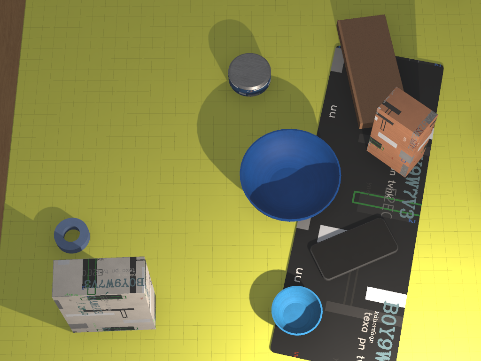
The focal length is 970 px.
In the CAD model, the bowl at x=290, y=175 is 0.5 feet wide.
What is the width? 0.5 feet
